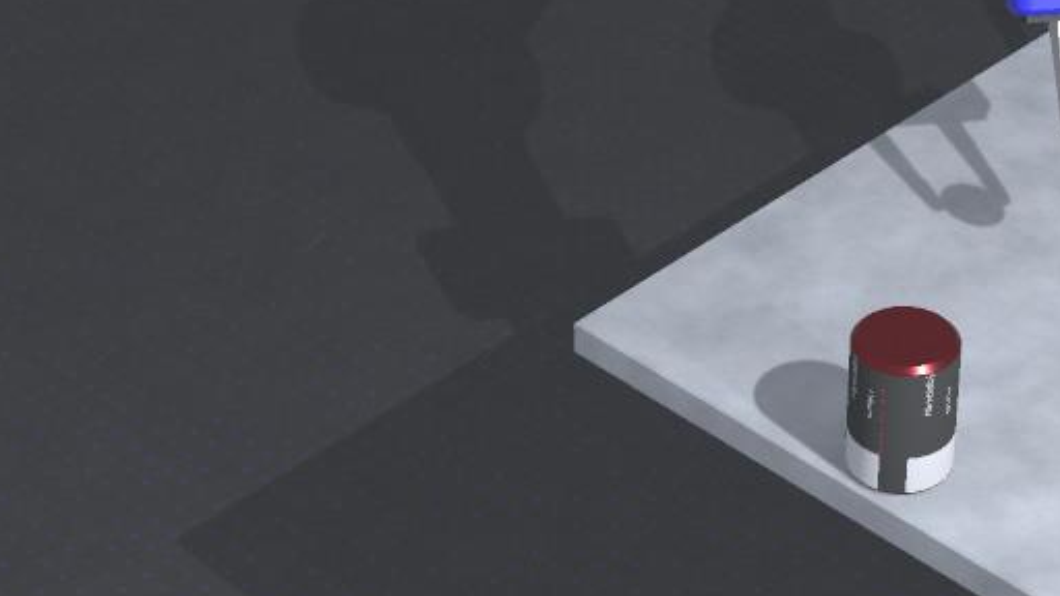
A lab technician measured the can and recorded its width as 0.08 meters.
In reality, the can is 0.08 meters wide.
